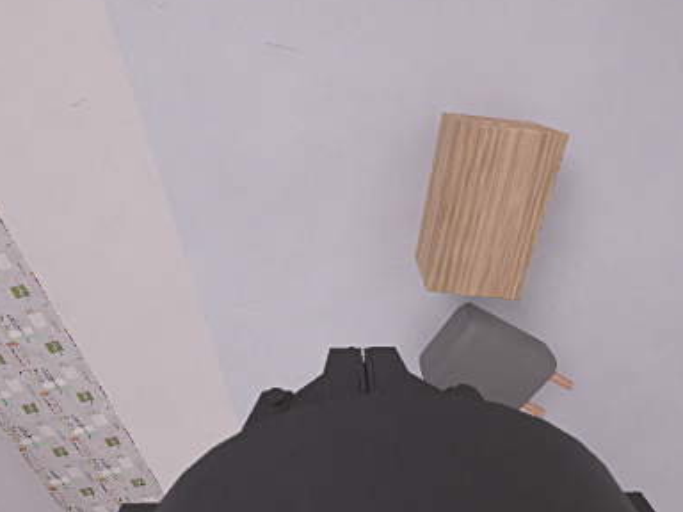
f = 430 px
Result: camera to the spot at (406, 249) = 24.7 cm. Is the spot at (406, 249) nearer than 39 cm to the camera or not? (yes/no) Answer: yes
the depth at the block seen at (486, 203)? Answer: around 19.3 cm
